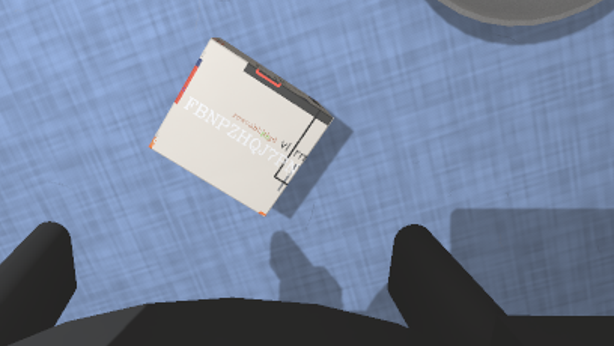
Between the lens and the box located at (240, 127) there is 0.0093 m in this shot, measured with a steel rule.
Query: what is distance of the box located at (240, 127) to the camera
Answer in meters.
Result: About 0.284 m, going by the photo. Is 0.0093 m a typo?
